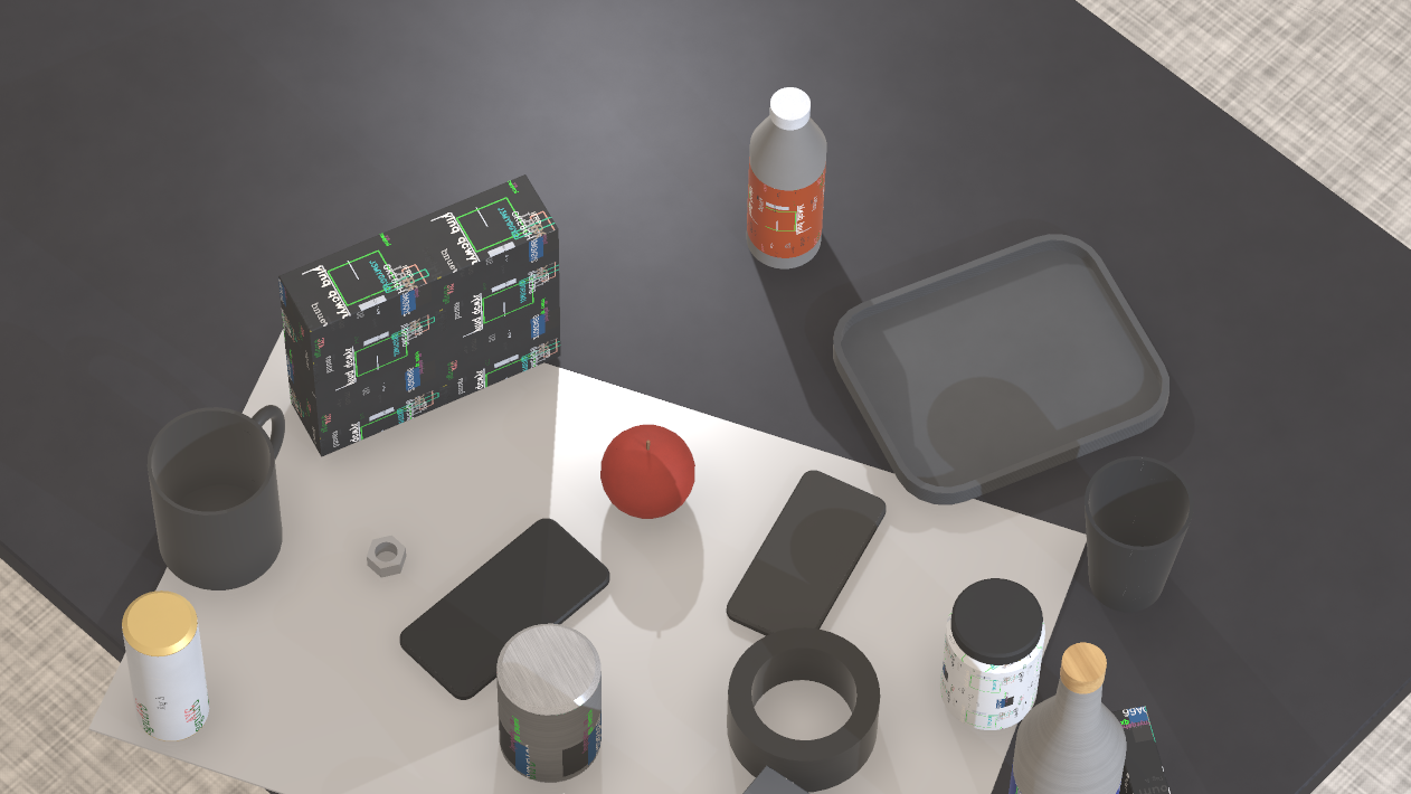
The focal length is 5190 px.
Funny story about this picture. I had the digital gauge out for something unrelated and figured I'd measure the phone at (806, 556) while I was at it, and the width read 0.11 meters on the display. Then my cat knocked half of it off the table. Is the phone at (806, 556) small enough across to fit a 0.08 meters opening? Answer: no
